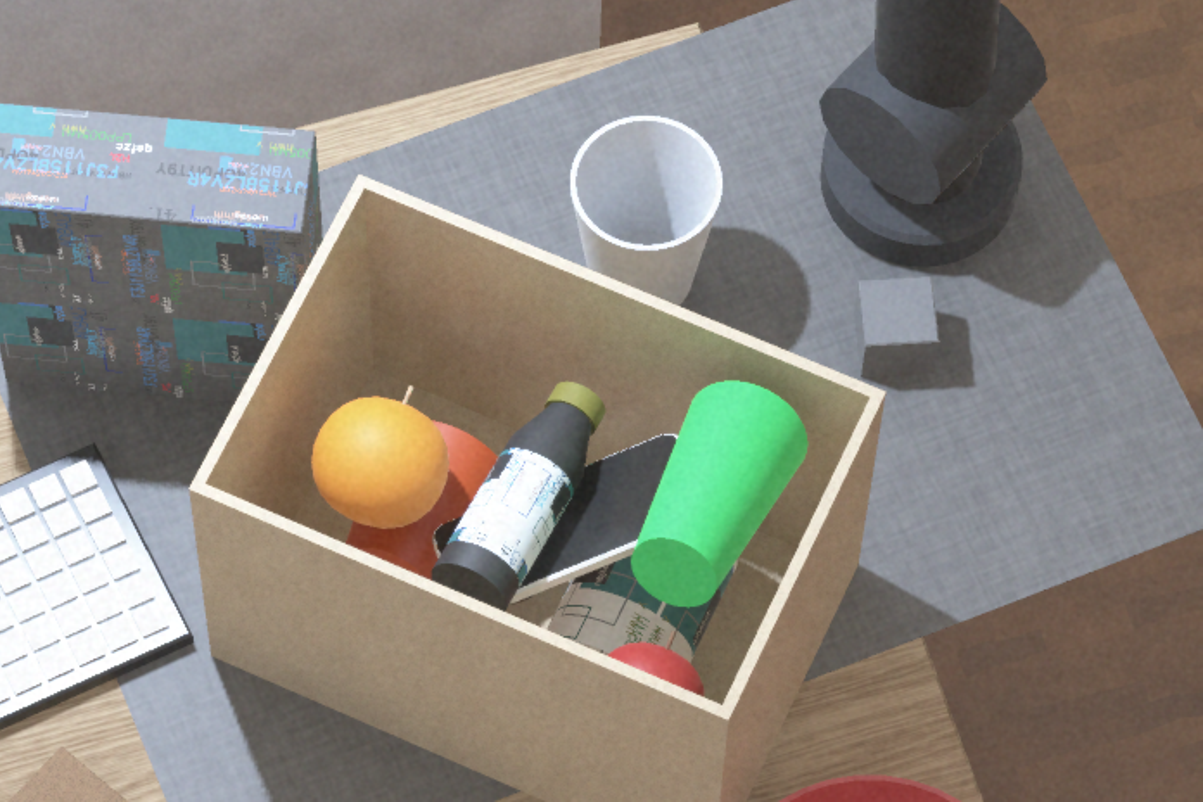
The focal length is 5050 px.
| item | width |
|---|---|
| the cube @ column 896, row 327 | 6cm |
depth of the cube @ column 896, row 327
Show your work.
Physical size = 6.0 cm, as given
Edges: (857, 328), (936, 324)
Apparent size = √((936 - 857)² + (328 - 324)²) = 79 px
Distance = focal length × physical size / apparent size = 5050 × 6.0 / 79 = 383.5 cm
